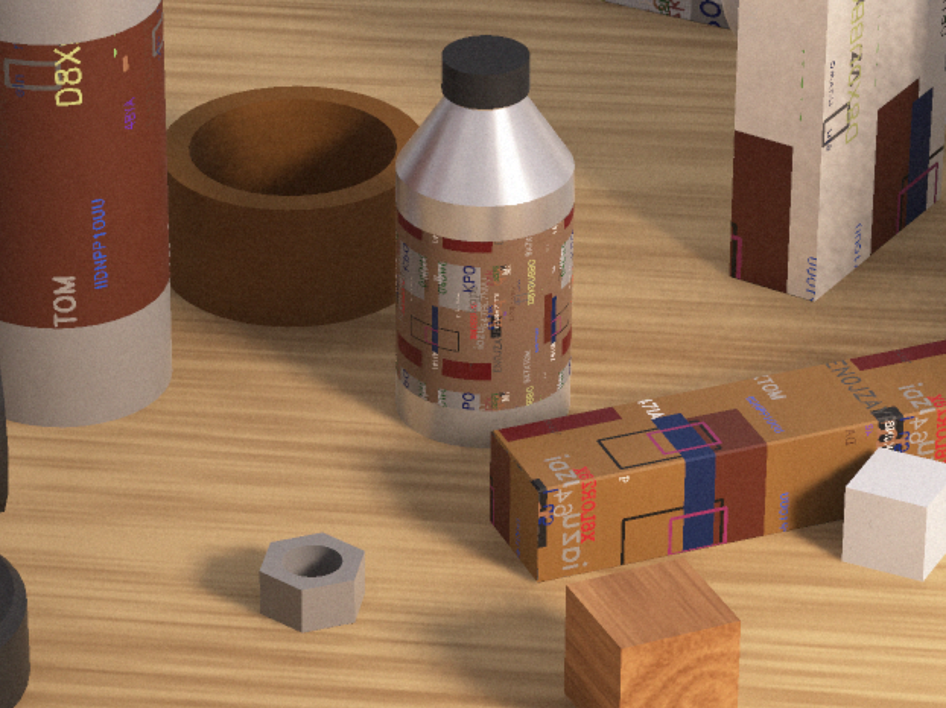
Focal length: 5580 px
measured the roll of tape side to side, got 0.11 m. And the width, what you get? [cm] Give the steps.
True size = 11.0 cm, as given
No estimate is needed, so the answer is 11.0 cm.
